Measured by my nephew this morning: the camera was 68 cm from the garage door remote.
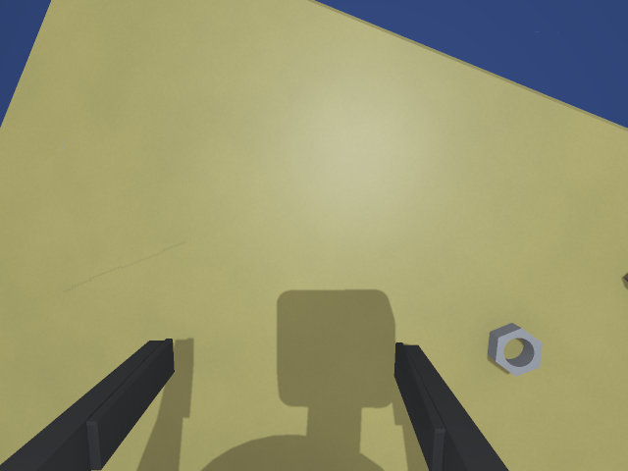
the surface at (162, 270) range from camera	13 cm
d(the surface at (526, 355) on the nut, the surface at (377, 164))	8 cm
